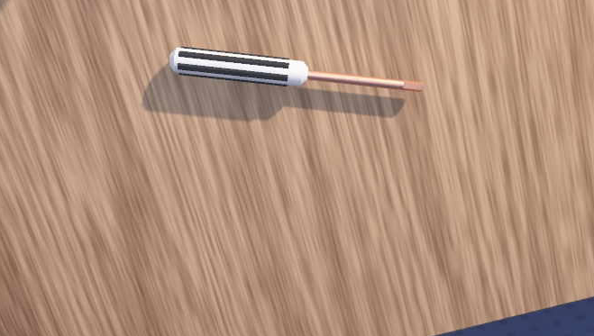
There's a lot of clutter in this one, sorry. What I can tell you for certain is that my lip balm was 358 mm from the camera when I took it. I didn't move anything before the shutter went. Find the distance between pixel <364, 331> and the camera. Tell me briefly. I'd estimate 335 mm.
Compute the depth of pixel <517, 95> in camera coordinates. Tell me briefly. I'd estimate 298 mm.
